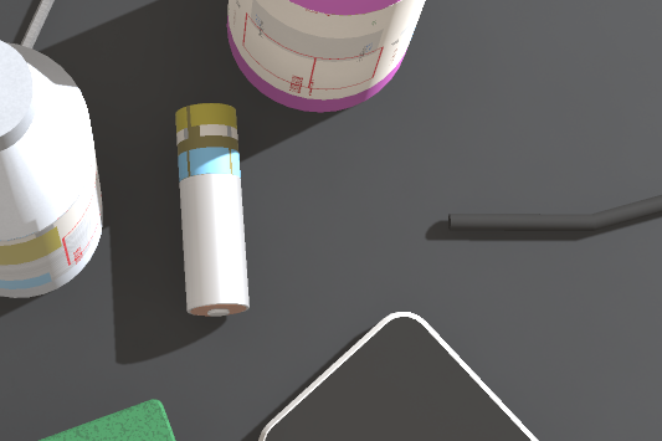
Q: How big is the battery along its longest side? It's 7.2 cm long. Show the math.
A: Physical size ≈ 7.2 cm (given)
So the length is 7.2 cm.
